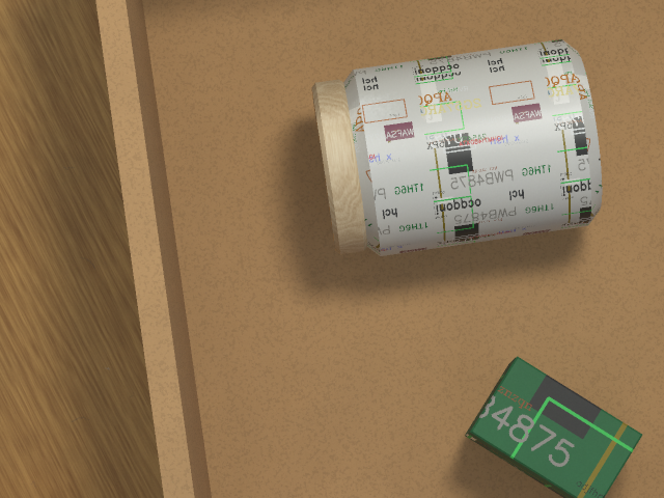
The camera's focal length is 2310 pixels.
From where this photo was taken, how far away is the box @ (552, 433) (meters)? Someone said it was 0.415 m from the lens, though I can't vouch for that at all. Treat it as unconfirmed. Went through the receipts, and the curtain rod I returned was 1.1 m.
1.035 m

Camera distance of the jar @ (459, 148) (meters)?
1.018 m

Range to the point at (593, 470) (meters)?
1.033 m

